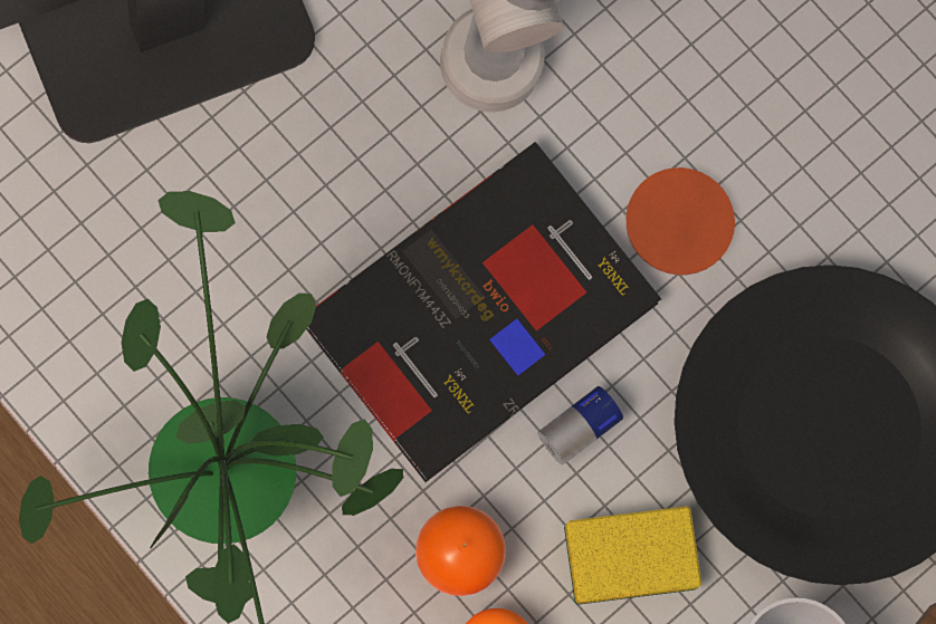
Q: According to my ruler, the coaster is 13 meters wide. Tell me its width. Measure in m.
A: About 0.09 meters, going by the photo. Is 13 meters a typo?
